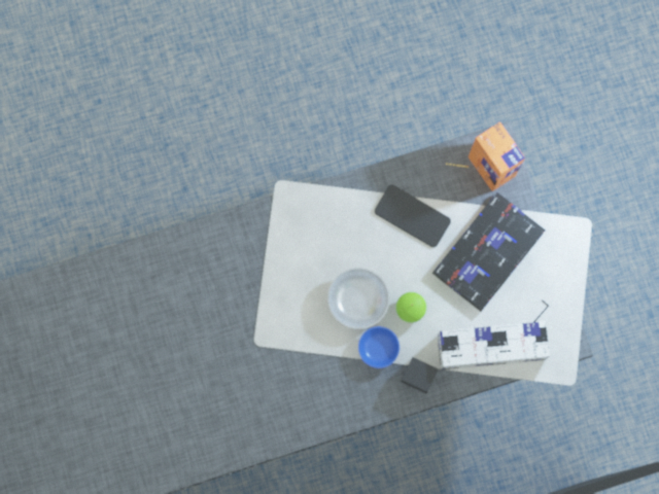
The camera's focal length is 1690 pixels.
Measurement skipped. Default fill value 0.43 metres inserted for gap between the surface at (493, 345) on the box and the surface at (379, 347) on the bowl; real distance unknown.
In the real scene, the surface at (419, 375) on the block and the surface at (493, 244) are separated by 0.32 metres, point to point.
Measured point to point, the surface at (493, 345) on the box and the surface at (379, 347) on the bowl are 0.24 metres apart.
